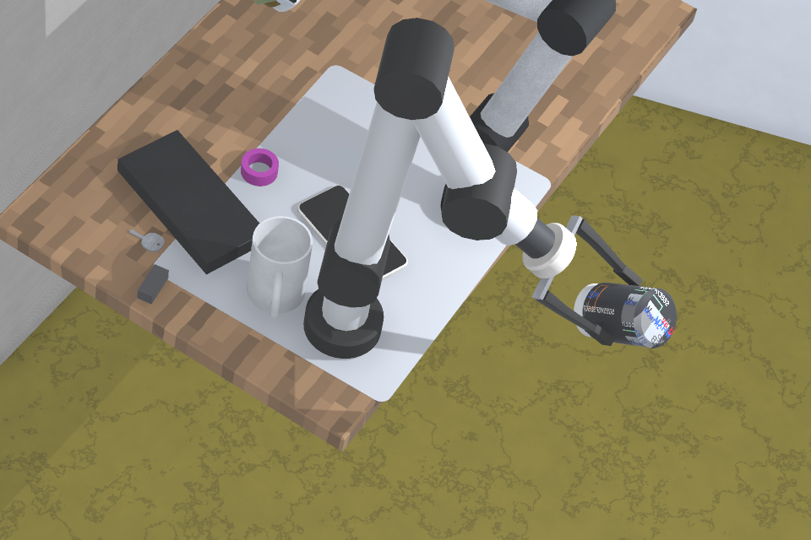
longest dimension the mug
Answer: approx. 0.13 metres
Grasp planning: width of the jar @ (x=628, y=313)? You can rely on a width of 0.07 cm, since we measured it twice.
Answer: About 0.07 metres, going by the photo. Is 0.07 cm a typo?
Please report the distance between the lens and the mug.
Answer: approx. 2.73 metres
